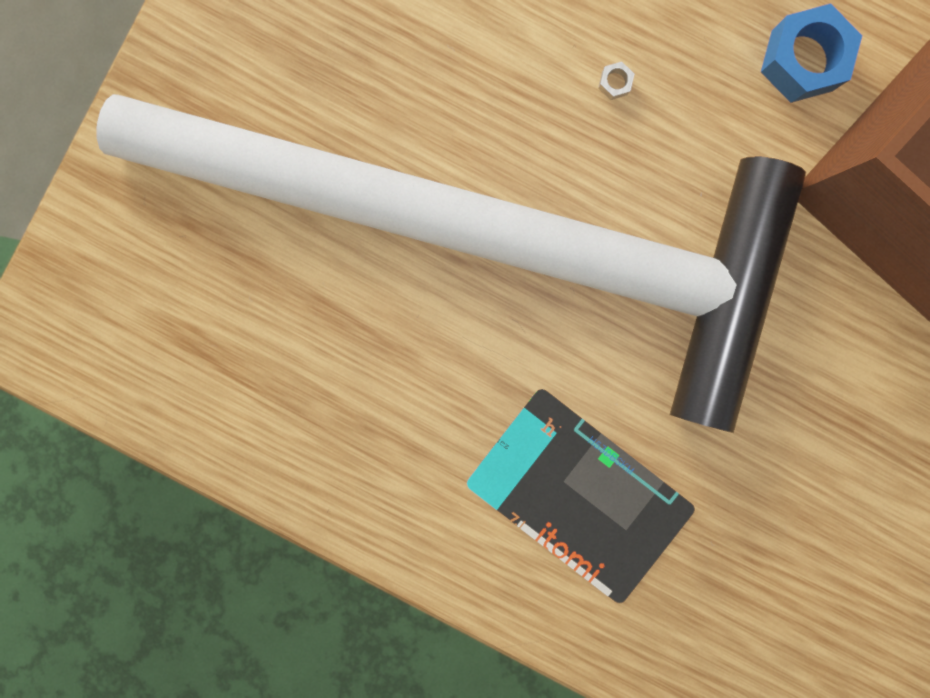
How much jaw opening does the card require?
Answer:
5.4 centimetres.
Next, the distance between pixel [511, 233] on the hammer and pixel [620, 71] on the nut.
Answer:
8.8 centimetres.
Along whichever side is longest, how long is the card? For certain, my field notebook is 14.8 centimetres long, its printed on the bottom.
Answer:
8.6 centimetres.
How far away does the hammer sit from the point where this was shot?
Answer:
33 centimetres.
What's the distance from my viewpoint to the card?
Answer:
35.7 centimetres.
